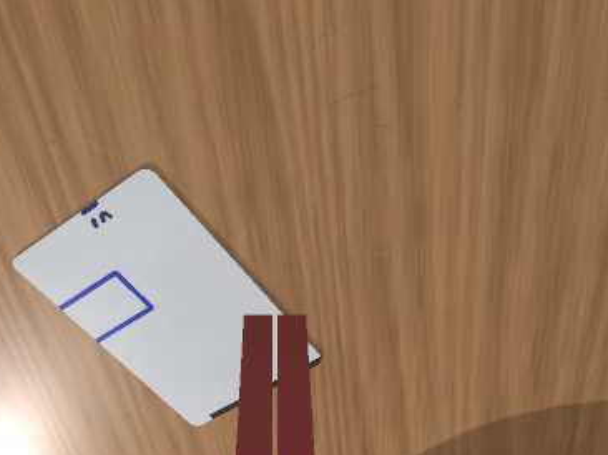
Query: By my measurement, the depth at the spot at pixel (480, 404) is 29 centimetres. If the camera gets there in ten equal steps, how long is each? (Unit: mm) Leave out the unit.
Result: 29
